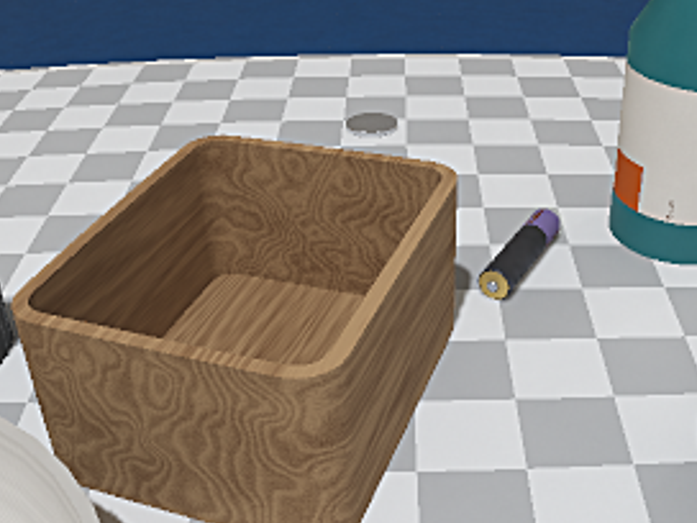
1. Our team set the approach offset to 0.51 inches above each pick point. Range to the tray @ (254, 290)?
12 inches
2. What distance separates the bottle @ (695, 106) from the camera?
11 inches
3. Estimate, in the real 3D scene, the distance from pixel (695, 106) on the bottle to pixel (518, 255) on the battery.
3 inches
